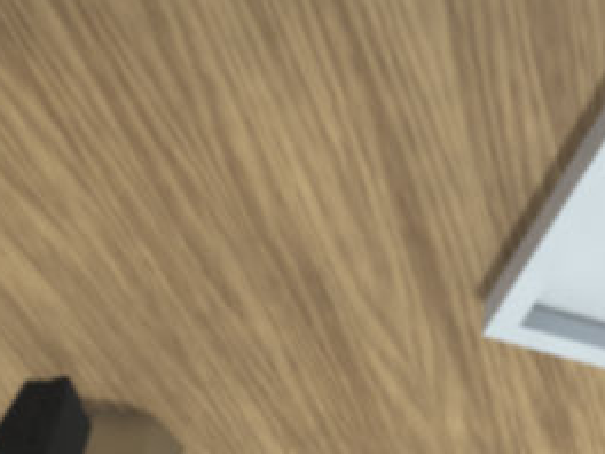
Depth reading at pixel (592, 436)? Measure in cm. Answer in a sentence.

It's 29.8 centimetres away.

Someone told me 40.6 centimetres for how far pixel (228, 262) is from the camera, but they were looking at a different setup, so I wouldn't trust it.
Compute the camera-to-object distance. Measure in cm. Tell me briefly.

26.4 centimetres, roughly.

